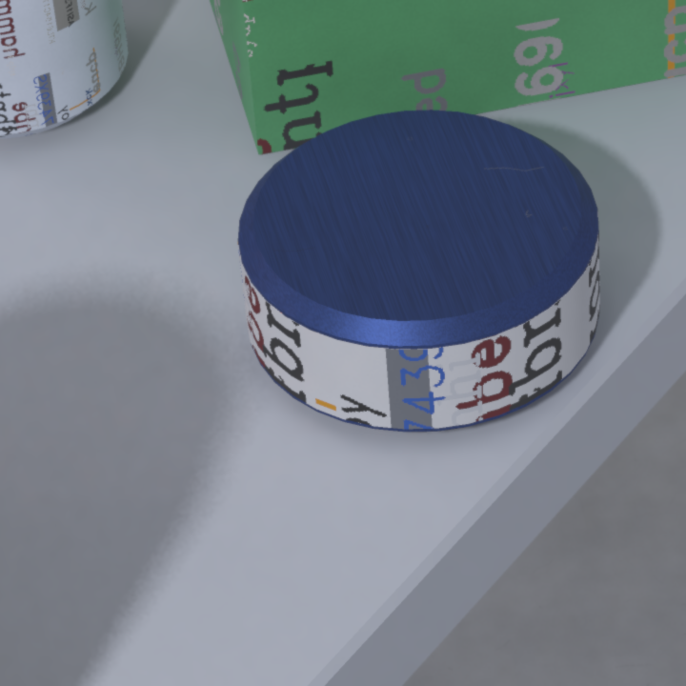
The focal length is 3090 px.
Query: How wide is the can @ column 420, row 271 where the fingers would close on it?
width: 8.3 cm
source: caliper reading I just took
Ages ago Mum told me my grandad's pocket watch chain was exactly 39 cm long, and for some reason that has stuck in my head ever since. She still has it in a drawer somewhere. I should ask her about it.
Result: 8.3 cm
